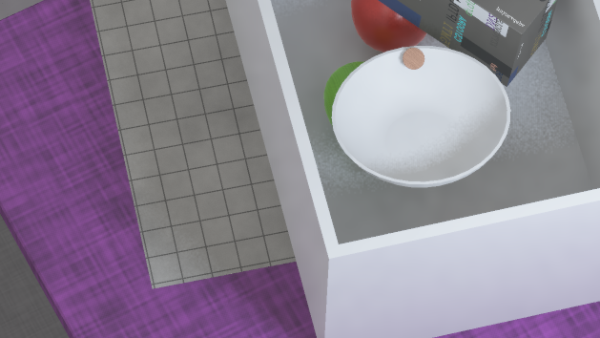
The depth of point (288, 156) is 2.63 meters.
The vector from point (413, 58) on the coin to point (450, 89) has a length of 0.04 meters.
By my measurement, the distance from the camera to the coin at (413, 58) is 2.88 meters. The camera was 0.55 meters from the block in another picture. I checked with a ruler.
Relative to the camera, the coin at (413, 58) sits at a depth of 2.88 meters.
